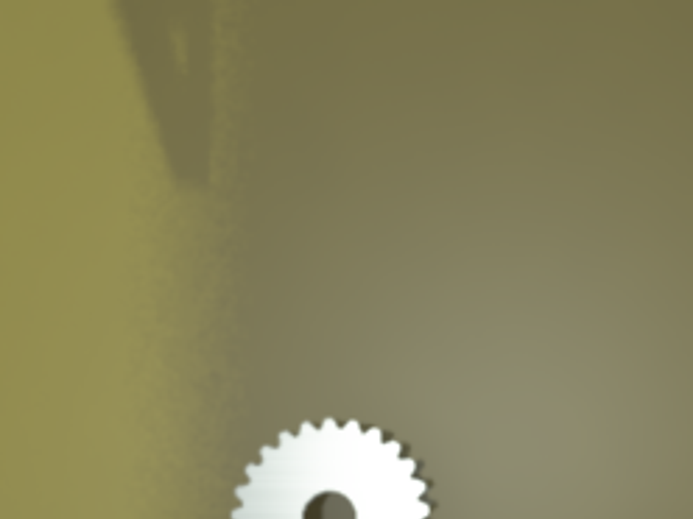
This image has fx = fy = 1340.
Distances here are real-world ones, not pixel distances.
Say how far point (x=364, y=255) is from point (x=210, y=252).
~24 mm.
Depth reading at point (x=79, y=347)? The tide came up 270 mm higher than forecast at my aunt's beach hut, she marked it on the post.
~212 mm.
